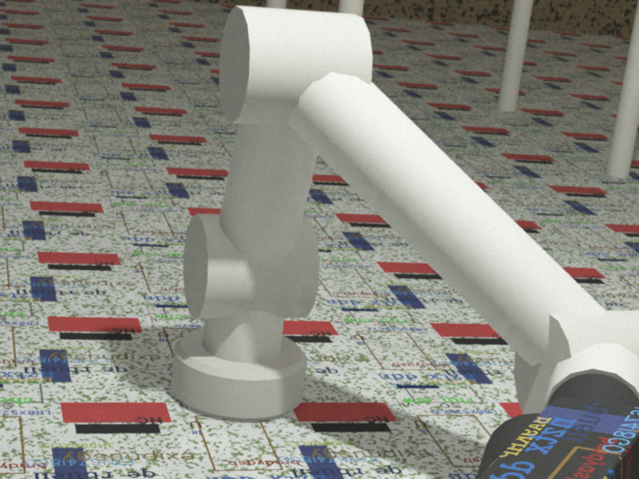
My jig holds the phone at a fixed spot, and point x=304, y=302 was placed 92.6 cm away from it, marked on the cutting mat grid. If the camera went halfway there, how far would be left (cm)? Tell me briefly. That would be 46.3 cm.
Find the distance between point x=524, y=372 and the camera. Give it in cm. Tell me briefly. The distance from the camera to point x=524, y=372 is 81.4 cm.
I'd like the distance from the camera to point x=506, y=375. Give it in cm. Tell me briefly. Along the camera's viewing axis, point x=506, y=375 is 106.7 cm out.
